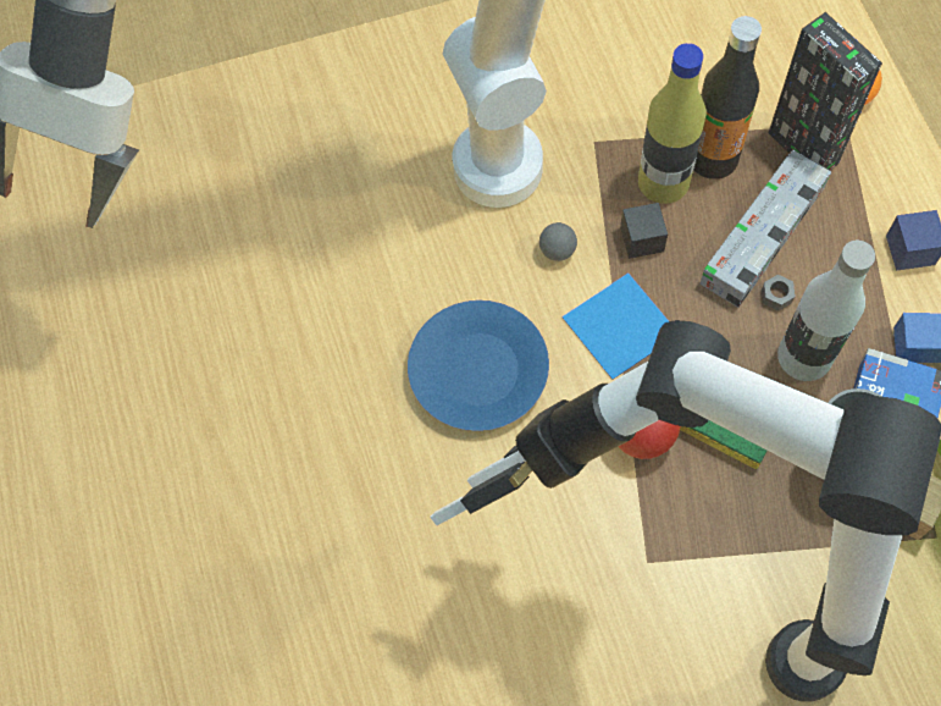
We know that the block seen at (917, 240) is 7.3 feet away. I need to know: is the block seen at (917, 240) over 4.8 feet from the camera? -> yes
